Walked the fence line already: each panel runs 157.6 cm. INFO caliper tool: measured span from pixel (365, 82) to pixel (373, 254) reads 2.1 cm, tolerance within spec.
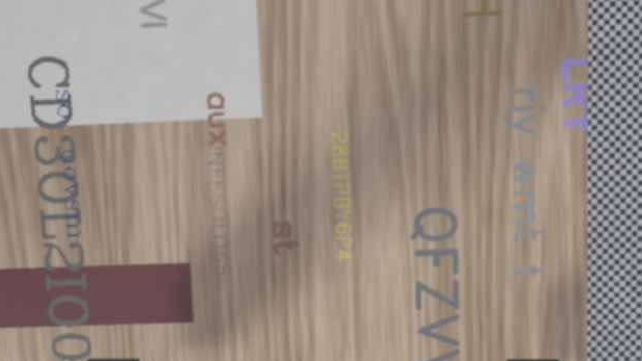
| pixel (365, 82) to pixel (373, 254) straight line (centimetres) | 2.1 |
